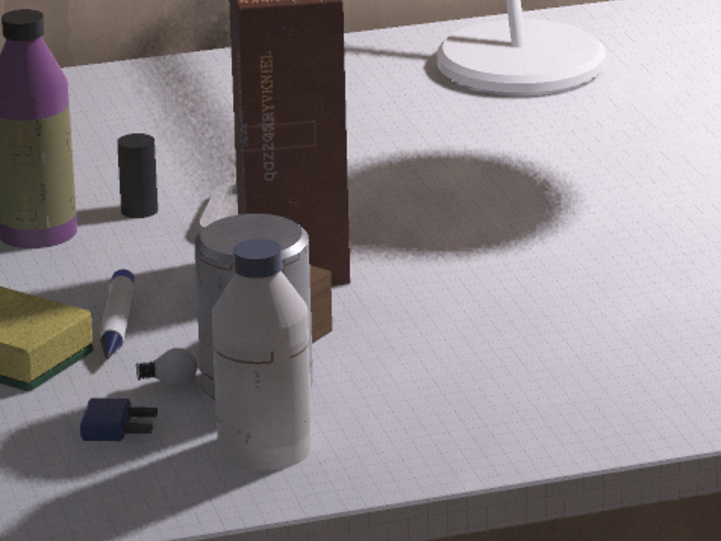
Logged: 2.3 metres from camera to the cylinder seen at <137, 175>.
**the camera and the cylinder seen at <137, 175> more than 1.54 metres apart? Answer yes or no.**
yes

